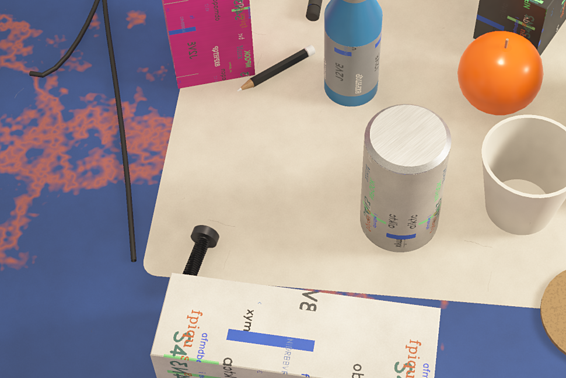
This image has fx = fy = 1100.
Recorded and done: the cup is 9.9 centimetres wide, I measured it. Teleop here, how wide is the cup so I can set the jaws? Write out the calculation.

Physical size ≈ 9.9 cm, as given
So the width is 9.9 cm.
